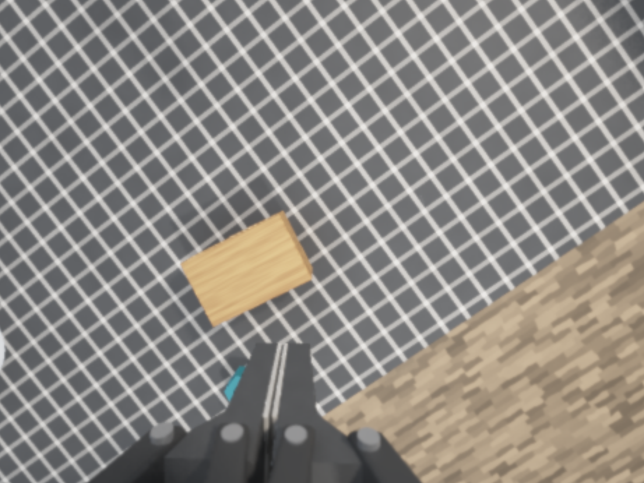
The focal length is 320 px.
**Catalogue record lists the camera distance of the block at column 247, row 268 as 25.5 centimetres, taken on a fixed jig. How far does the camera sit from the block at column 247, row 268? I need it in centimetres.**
25.5 centimetres.

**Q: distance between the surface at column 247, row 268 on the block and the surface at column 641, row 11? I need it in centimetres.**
Approximately 39.9 centimetres.

